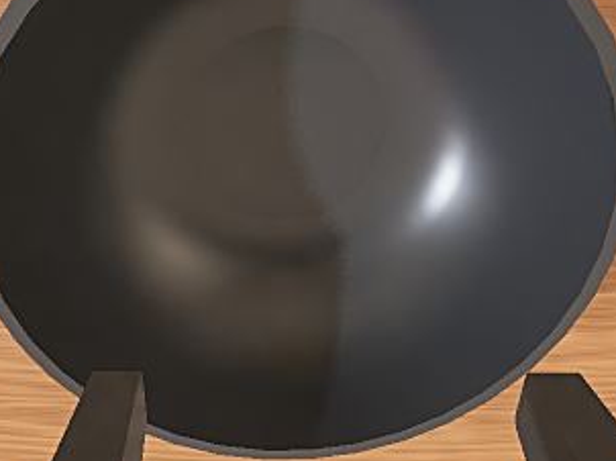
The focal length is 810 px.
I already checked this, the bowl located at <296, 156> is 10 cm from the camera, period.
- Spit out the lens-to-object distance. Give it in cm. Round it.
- 10 cm
